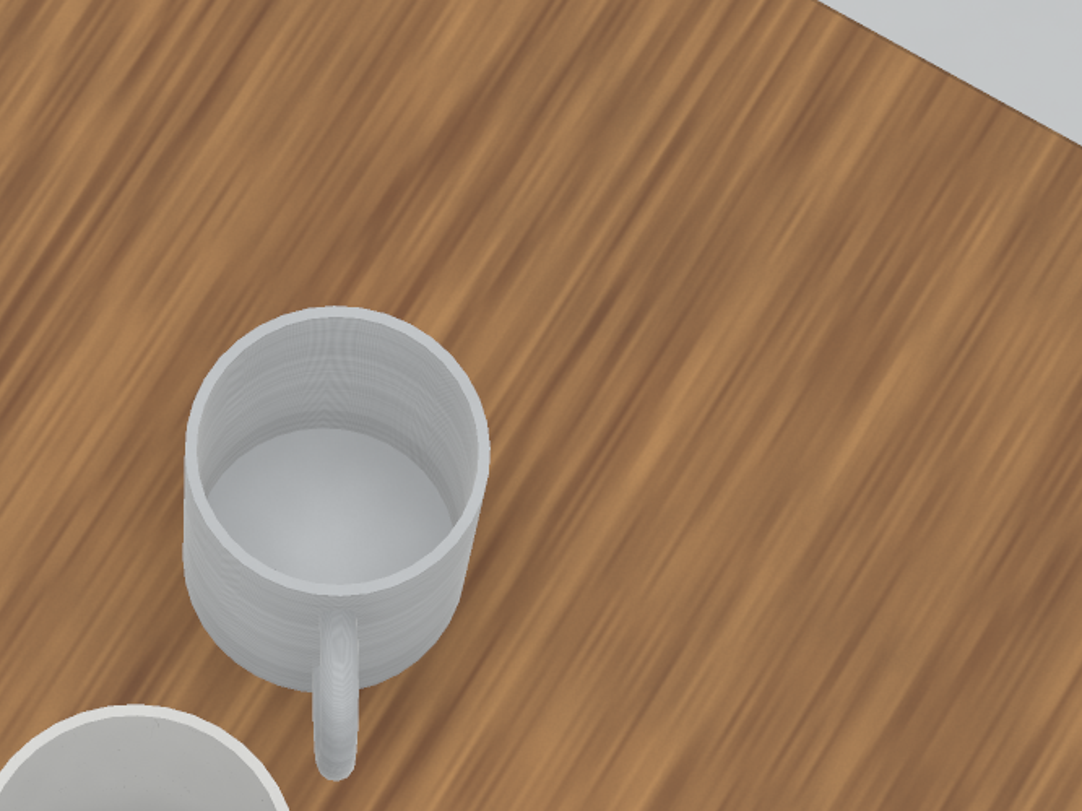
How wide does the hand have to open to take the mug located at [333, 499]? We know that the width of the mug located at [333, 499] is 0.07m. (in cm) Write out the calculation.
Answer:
Actual span = 7.0 cm (given)
Answer: 7.0 cm
